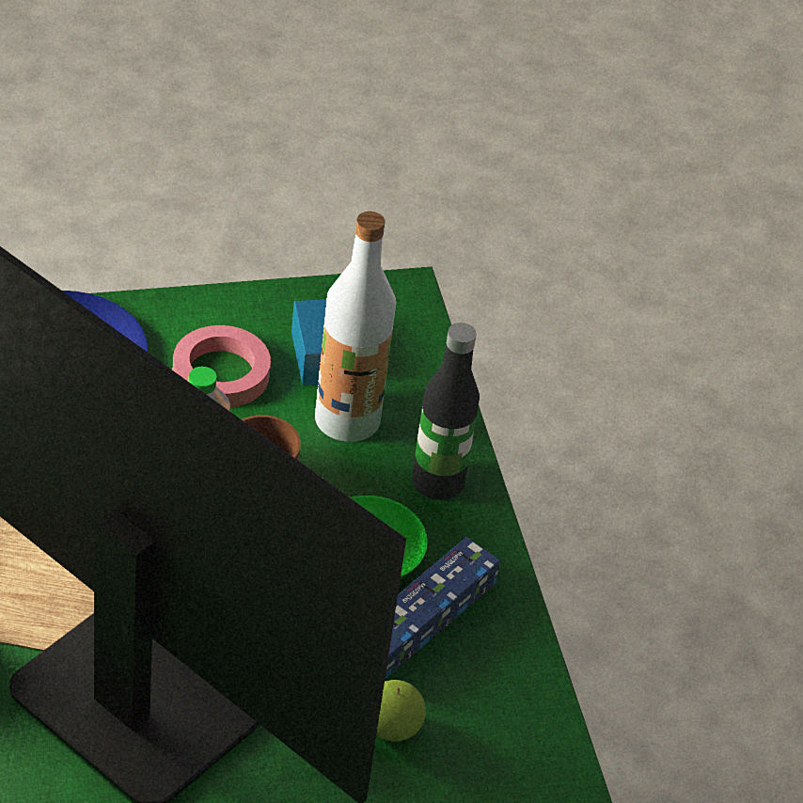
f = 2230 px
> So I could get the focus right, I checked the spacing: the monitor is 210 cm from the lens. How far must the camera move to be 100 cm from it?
110 cm
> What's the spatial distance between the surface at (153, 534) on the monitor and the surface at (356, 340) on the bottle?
48 cm
